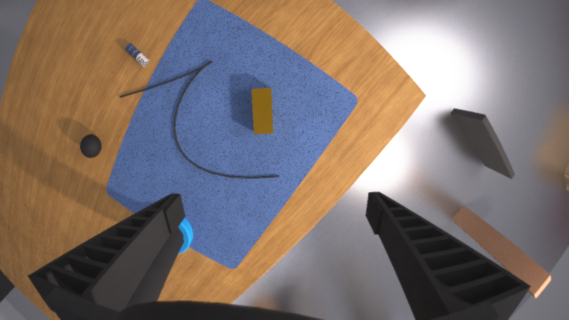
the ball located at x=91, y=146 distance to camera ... 13 inches.
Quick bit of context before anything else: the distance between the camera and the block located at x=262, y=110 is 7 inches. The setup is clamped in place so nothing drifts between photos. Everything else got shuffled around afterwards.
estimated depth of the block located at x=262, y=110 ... 7 inches.
